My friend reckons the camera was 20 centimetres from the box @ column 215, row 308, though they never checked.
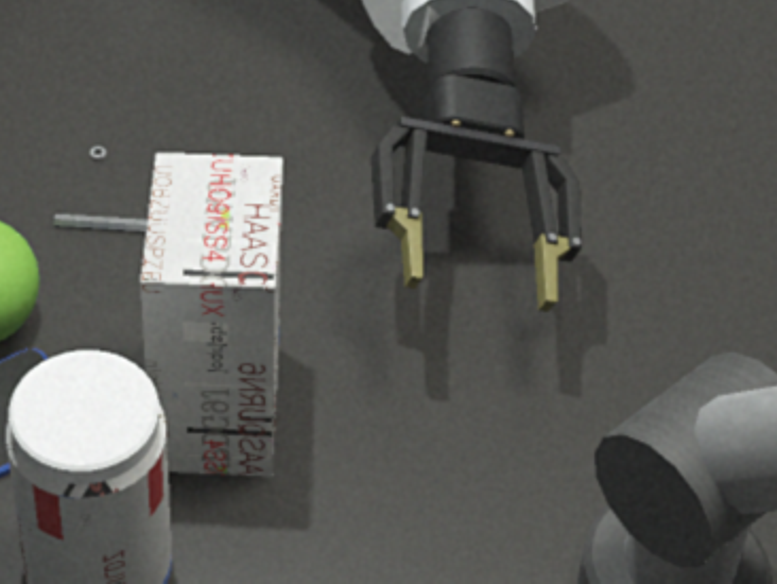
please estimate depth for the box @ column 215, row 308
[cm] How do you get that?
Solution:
Actual size ≈ 7.2 cm
Edges: (142, 313), (278, 315)
Apparent size = sqrt((278 - 142)^2 + (315 - 313)^2) = 136 px
Focal length ≈ 1890 px
Distance from the camera = focal length * actual size / apparent size = 1890 * 7.2 / 136 = 100.1 cm
